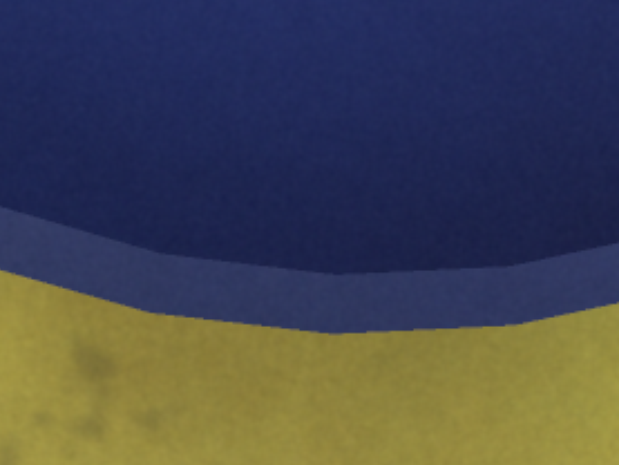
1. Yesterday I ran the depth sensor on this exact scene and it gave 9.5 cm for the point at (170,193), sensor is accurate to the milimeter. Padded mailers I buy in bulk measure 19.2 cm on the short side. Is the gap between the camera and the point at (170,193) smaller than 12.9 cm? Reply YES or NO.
YES
